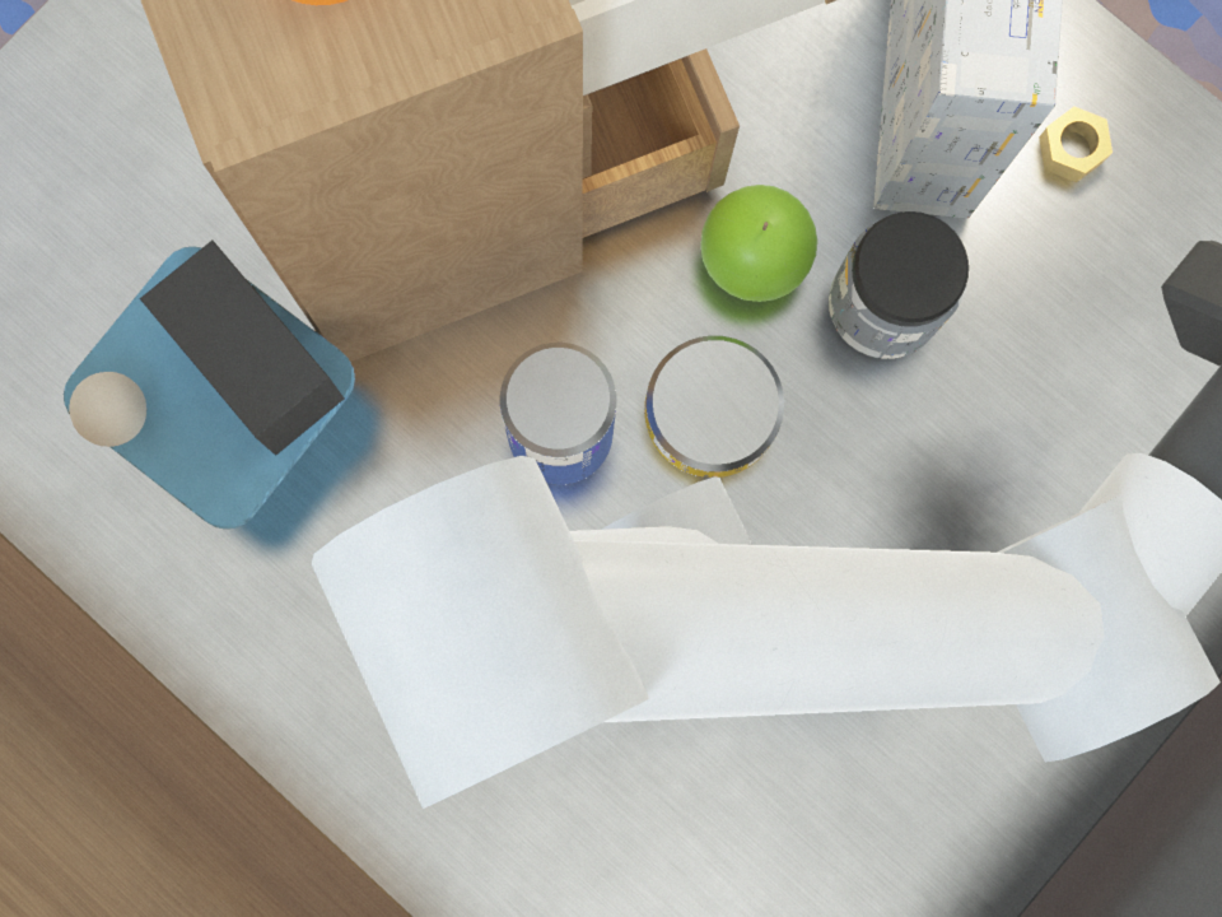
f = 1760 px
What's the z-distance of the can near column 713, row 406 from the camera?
About 1.075 meters.
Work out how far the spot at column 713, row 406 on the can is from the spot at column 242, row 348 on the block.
About 0.29 meters.
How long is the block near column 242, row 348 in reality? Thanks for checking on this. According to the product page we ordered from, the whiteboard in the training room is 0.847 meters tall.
About 0.114 meters.
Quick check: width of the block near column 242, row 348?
About 0.051 meters.
